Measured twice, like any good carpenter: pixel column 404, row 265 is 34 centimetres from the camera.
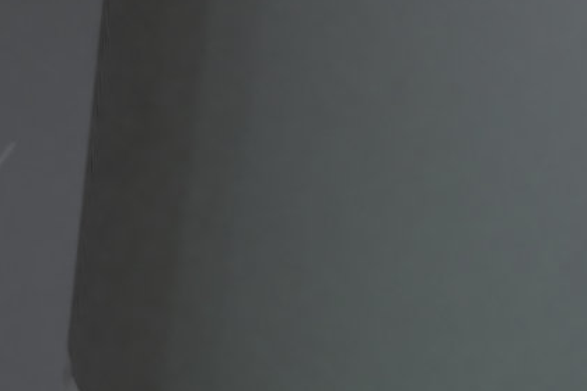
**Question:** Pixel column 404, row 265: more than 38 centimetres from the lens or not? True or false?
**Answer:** False

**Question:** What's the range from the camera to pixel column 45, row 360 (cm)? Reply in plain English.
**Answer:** That's 60 centimetres.

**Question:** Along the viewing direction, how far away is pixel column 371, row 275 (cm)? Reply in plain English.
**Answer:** The depth is 34 centimetres.

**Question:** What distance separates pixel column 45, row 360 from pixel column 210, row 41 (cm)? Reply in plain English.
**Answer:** Straight line: 27 centimetres.

